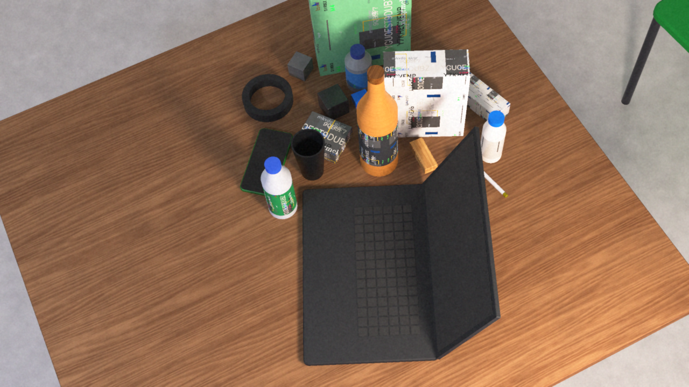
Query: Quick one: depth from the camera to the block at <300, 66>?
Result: 1.9 metres
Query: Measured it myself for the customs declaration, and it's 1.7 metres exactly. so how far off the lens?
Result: 1.7 metres
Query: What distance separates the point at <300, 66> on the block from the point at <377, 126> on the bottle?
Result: 0.3 metres
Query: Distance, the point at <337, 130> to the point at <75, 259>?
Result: 0.51 metres
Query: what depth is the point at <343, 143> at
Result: 1.63 metres
